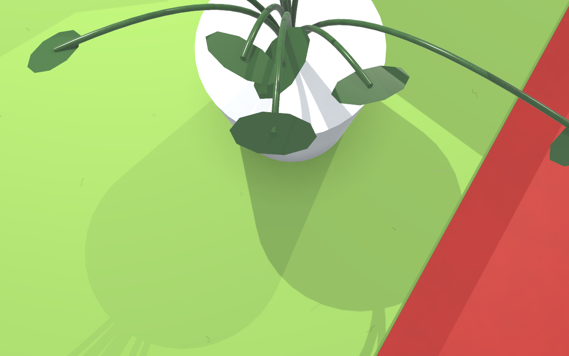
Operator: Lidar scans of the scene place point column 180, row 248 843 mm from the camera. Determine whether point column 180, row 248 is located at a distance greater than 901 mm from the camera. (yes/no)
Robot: no
